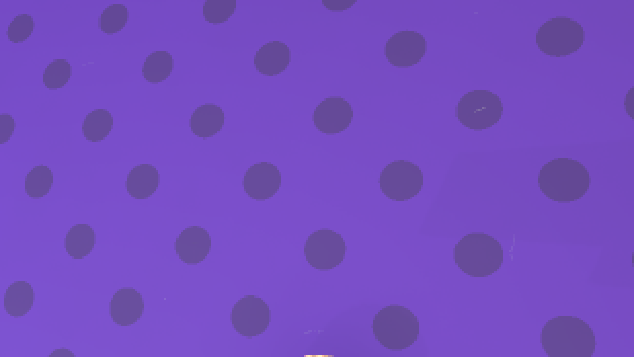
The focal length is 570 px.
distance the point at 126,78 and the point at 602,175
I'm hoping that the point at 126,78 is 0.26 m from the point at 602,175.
approximately 0.201 m
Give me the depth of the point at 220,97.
approximately 0.252 m
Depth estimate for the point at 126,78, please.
approximately 0.265 m
